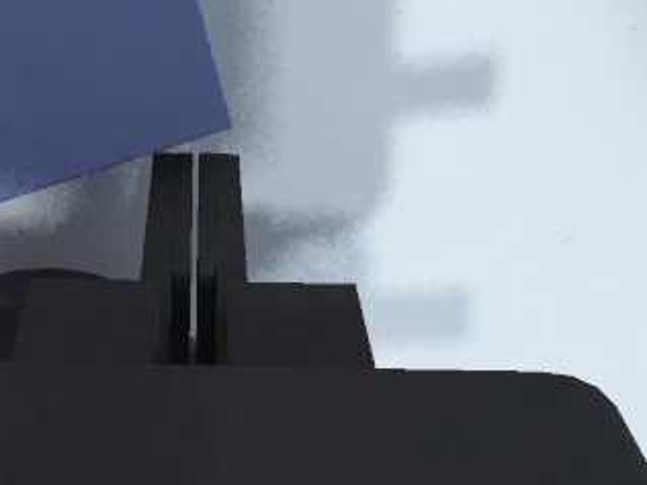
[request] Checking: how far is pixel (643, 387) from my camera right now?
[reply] about 19.1 cm
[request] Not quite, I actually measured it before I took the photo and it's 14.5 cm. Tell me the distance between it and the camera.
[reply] 14.5 cm
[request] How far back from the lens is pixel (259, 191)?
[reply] about 11.6 cm
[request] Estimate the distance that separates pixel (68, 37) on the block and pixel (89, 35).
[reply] about 0.2 cm
